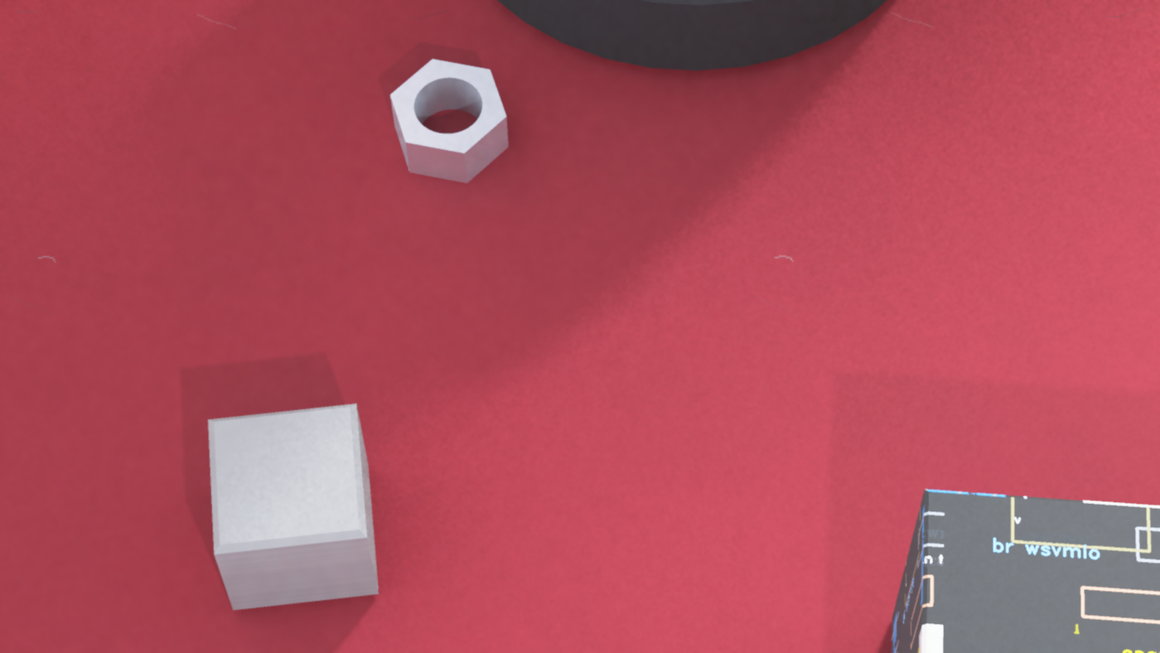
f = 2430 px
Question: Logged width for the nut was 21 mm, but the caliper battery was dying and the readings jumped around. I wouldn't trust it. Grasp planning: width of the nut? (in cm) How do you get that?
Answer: Distance ≈ 59.6 cm
Endpoints: (399, 138), (501, 103)
Size in the image = √((501 - 399)² + (138 - 103)²) = 108 px
Physical size = distance · size in the image / focal length = 59.6 · 108 / 2430 = 2.6 cm
